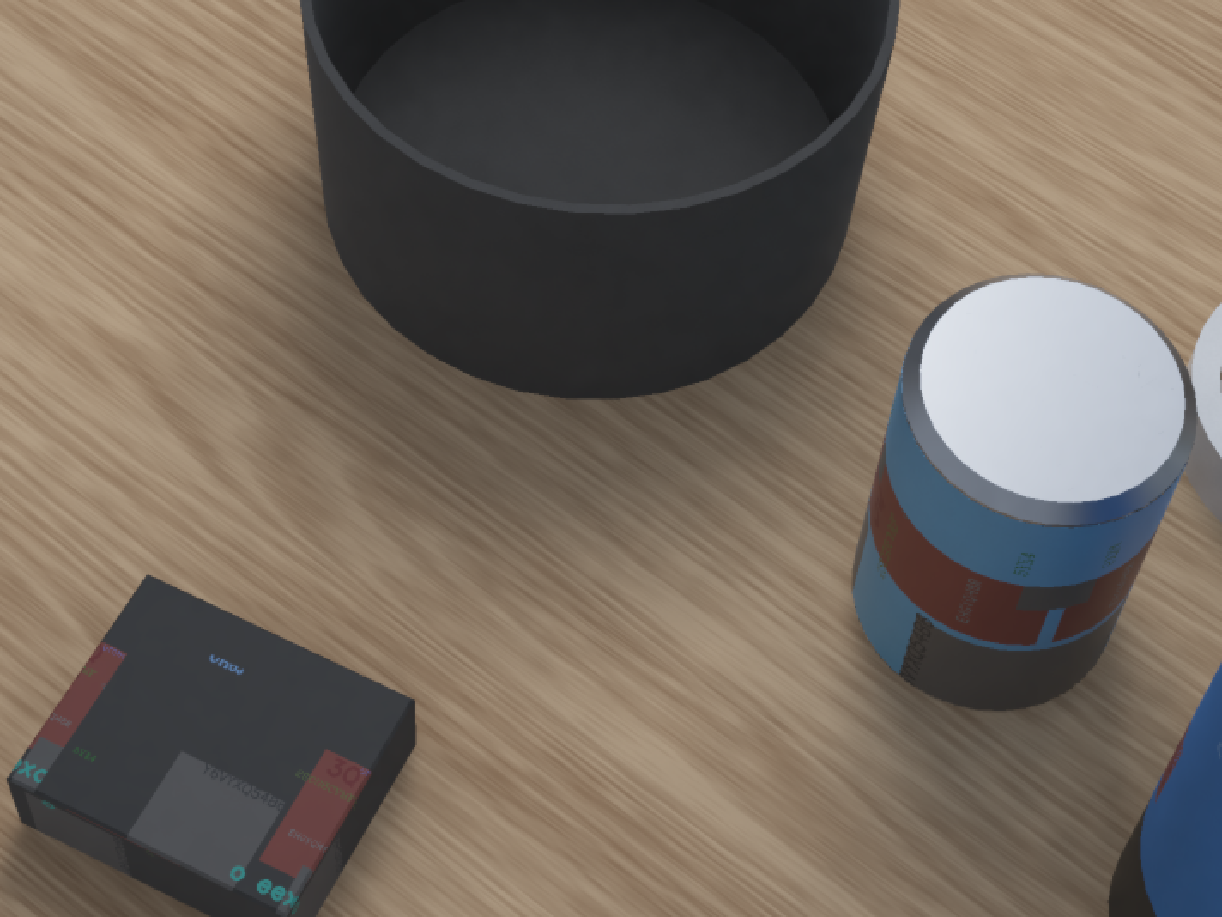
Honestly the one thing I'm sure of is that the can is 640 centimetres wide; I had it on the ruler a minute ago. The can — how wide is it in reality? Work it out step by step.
640 centimetres can't be right, so I'll go by the picture.
Distance: about 63.5 cm
Opposite edges: (884, 440), (1149, 546)
Size in pixels = sqrt((1149 - 884)^2 + (546 - 440)^2) = 285 px
Focal length: about 2540 px
True size = distance * size in pixels / focal length = 63.5 * 285 / 2540 = 7.1 cm
